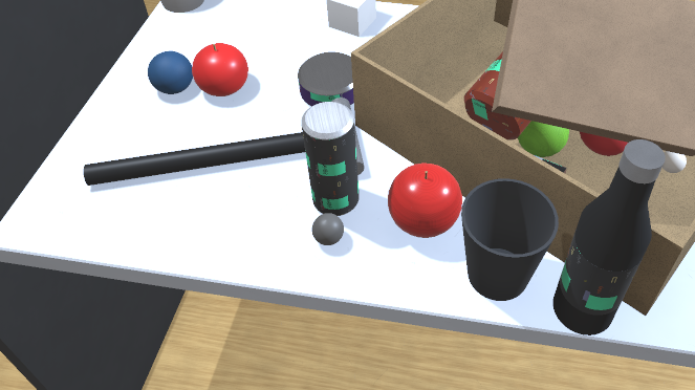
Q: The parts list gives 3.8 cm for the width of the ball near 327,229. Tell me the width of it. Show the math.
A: True size: about 3.8 cm (as stated)
So the width is 3.8 cm.
